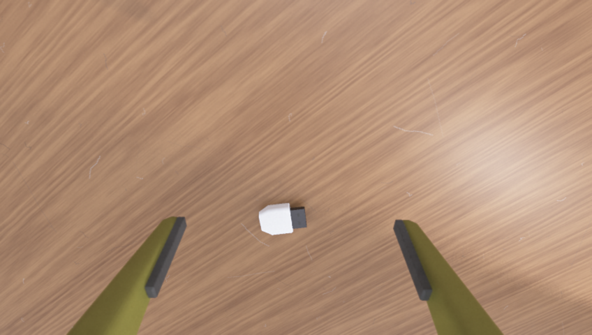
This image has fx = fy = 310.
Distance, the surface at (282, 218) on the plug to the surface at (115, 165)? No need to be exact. Estimated: 10 centimetres.
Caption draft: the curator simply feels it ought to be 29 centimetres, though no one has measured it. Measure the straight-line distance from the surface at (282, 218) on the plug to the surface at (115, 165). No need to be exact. Somewhere around 10 centimetres.
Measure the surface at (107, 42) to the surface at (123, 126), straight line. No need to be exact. Looks like 4 centimetres.
